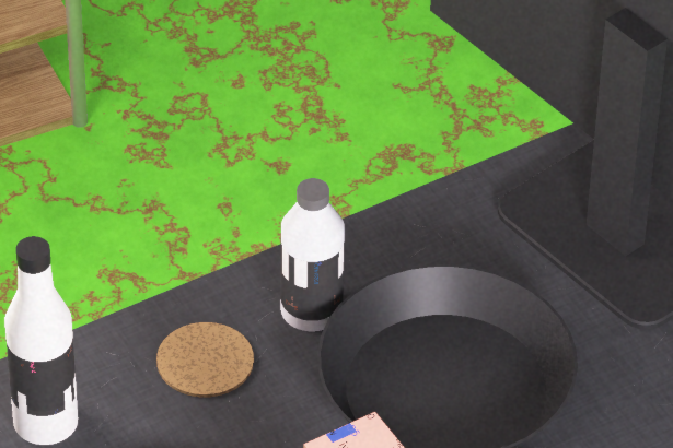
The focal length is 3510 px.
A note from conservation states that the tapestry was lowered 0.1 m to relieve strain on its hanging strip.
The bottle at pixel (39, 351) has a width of 0.06 m.
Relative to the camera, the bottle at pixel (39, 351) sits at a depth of 3.14 m.
